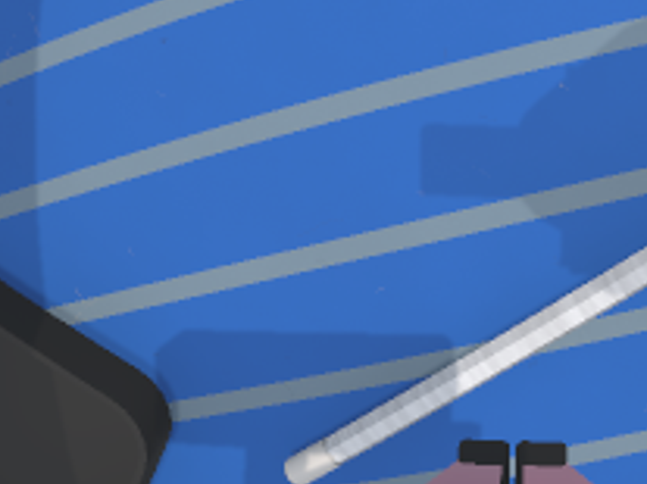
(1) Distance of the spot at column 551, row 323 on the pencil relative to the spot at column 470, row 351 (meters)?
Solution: 0.023 m
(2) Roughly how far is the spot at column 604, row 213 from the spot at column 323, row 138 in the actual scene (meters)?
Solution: 0.065 m
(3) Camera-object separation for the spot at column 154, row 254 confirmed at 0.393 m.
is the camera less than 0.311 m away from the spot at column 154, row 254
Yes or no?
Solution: no
